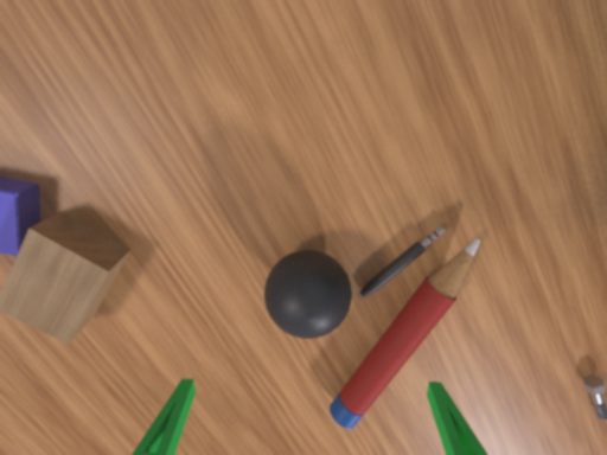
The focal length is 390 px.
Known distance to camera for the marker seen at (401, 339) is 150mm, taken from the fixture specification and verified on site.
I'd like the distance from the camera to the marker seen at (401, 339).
150mm
